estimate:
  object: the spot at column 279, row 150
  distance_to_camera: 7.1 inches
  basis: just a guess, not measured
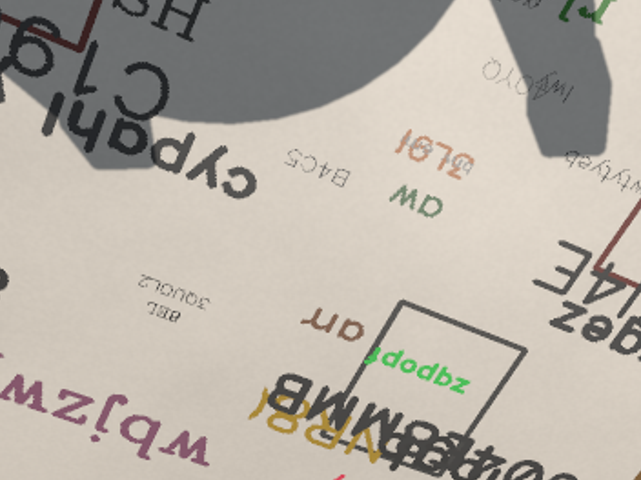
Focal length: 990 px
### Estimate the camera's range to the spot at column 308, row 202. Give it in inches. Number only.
5.2

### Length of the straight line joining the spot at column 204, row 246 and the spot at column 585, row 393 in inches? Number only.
2.4

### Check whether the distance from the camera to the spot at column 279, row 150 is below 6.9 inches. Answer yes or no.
Yes

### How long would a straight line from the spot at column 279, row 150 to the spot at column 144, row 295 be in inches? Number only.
1.2

